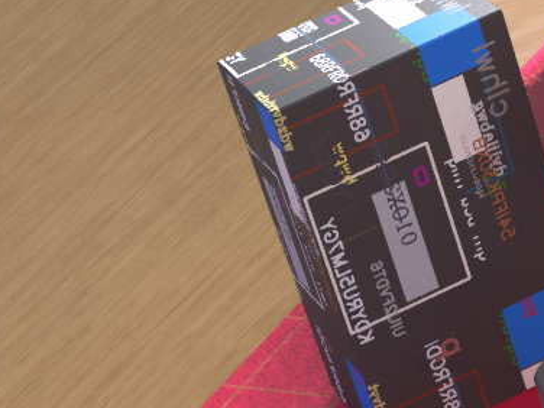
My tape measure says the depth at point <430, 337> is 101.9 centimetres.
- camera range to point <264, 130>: 99 centimetres
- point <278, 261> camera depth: 281 centimetres
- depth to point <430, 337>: 101.9 centimetres
